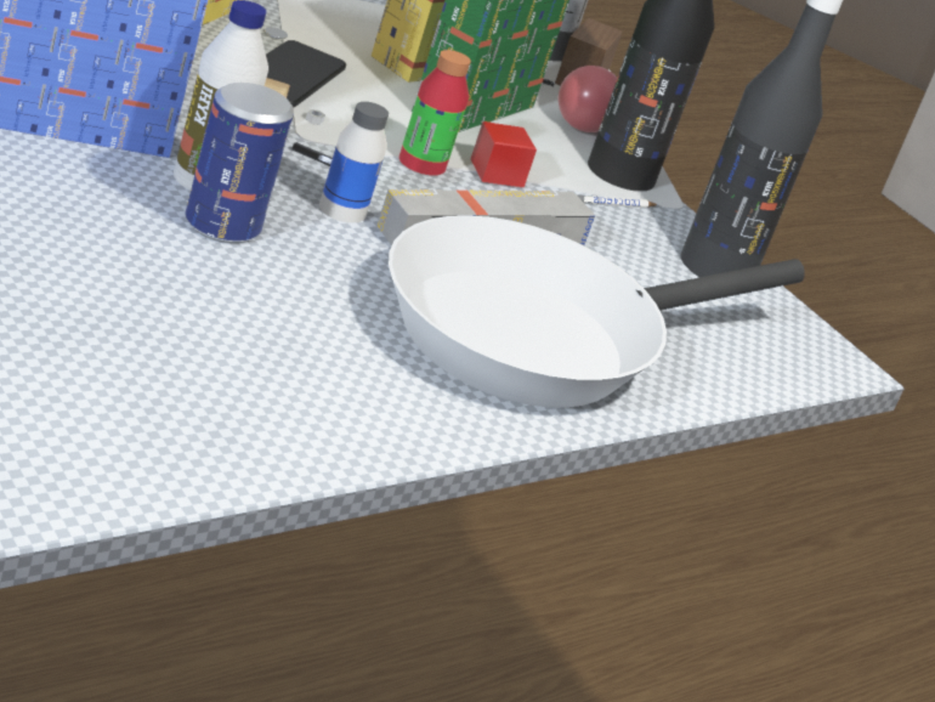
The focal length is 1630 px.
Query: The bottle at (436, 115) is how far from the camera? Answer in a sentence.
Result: Its depth is about 5.1 feet.
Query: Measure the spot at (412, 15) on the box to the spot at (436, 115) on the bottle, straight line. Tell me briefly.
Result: Close to 0.8 feet.
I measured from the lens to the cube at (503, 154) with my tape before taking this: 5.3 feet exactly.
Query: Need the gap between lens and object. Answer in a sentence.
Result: No need to estimate: it's 5.3 feet.
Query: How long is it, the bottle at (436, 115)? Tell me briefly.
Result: 0.4 feet end to end.
